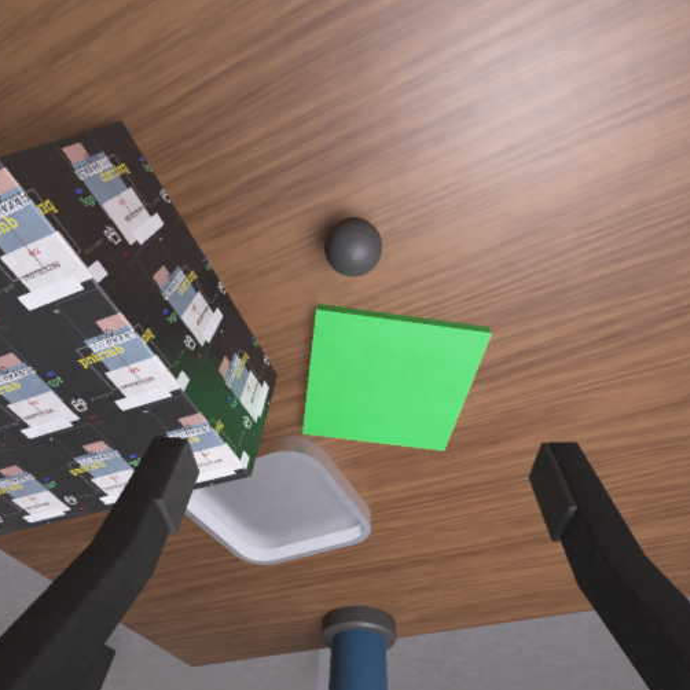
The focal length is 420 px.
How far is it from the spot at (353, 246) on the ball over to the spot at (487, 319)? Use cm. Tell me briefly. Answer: I'd say 10.5 centimeters.
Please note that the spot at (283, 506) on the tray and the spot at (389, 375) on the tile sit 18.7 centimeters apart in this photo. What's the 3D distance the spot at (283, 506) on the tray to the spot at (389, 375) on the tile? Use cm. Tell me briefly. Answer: It comes to 18.7 centimeters.
